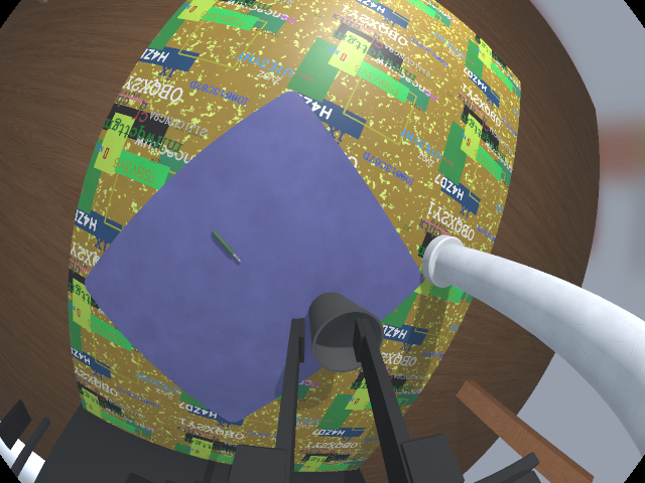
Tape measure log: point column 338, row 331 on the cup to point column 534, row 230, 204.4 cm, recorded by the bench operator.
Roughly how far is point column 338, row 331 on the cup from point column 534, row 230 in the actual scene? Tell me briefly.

204.4 cm

